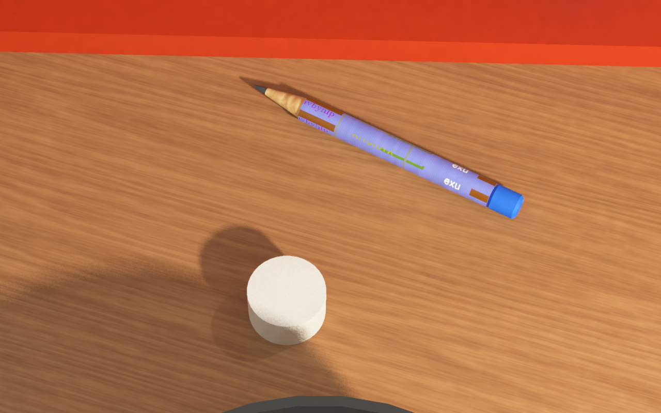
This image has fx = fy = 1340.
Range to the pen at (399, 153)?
Its depth is about 45.2 centimeters.
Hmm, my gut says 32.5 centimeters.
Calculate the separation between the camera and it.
It's roughly 45.2 centimeters from the lens.
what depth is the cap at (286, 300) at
I'd estimate 41.7 centimeters.
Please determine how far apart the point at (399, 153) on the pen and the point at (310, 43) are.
That's roughly 5.5 centimeters.
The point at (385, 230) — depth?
Looks like 44.6 centimeters.
